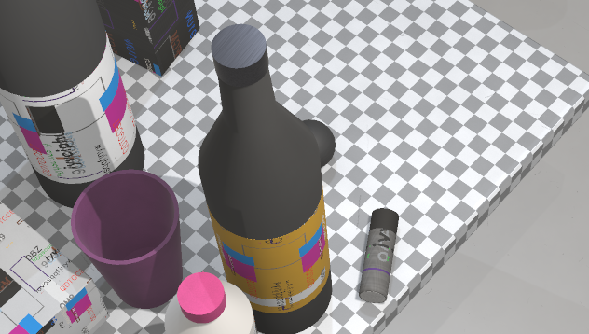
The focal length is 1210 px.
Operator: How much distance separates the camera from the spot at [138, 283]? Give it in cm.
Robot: 86
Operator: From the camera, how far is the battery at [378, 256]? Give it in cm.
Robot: 89.8
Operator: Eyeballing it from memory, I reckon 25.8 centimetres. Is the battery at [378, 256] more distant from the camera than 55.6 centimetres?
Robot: Yes
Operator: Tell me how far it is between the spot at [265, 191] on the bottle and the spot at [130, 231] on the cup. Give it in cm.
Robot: 21.9
